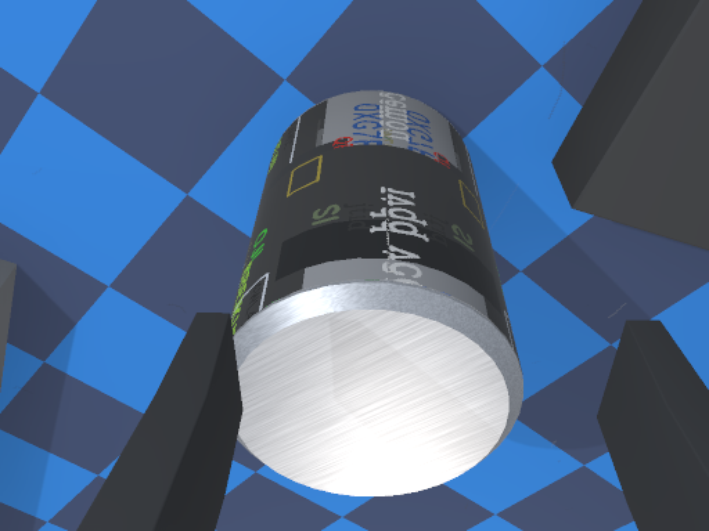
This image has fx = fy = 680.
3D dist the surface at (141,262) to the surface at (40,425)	12.4 cm
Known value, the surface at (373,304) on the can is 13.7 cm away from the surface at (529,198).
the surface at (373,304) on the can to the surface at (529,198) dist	13.7 cm
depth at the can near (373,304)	14.9 cm
